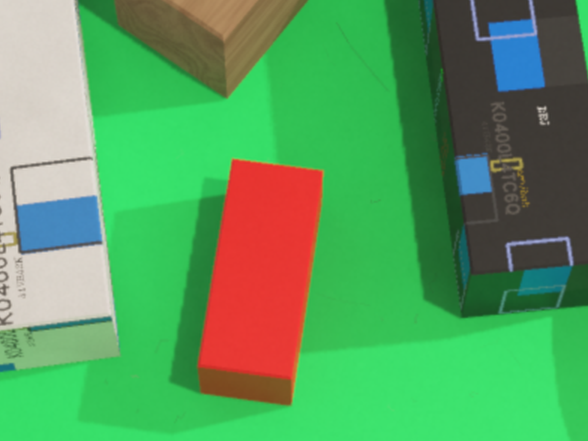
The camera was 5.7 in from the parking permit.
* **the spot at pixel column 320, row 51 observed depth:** 27.9 in
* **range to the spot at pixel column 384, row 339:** 26.6 in
